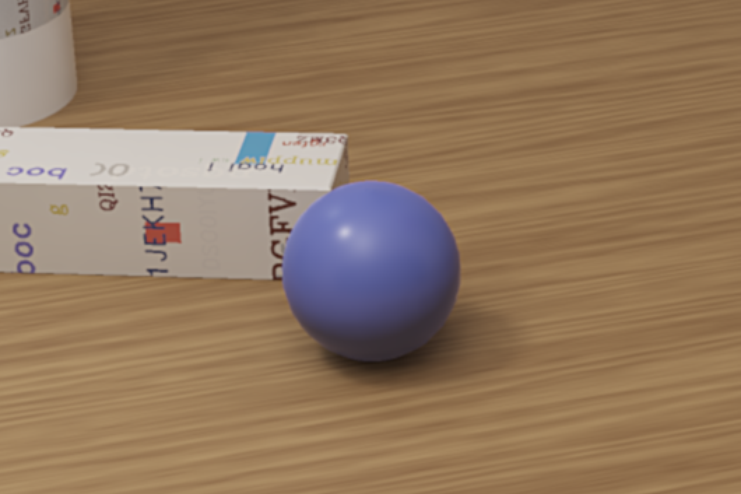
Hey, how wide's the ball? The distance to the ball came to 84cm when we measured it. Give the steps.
Distance from the camera ~ 84.0 cm, as given
Edge pixels: (283, 271), (459, 271)
Span in pixels = 459 - 283 = 176 px
Focal length ~ 2530 px
True span = distance from the camera * span in pixels / focal length = 84.0 * 176 / 2530 = 5.8 cm
